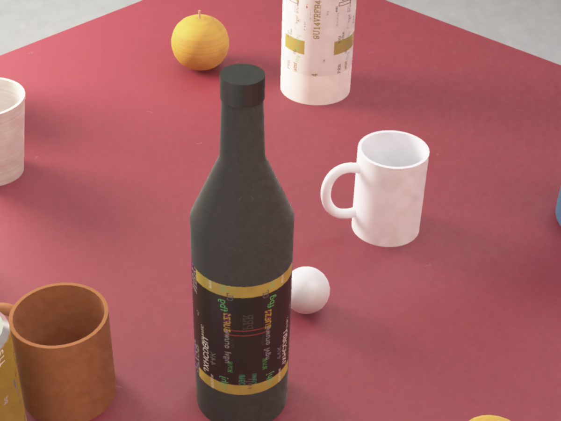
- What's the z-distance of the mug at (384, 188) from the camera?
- Roughly 95.8 cm from the viewpoint.
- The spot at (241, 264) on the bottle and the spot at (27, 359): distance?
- Roughly 19.4 cm in a straight line.
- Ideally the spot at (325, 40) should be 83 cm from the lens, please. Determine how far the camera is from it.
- It's roughly 117.5 cm from the lens.
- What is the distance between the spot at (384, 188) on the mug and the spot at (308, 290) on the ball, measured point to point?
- Somewhere around 13.8 cm.
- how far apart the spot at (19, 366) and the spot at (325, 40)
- About 57.2 cm, straight-line.
